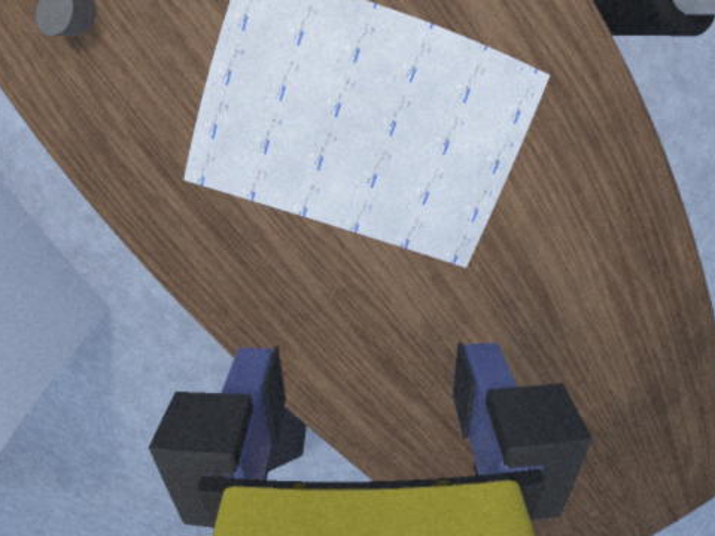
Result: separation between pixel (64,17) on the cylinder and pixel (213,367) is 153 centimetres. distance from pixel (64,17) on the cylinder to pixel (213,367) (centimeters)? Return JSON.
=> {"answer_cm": 153}
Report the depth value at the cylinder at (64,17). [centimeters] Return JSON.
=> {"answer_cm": 31.8}
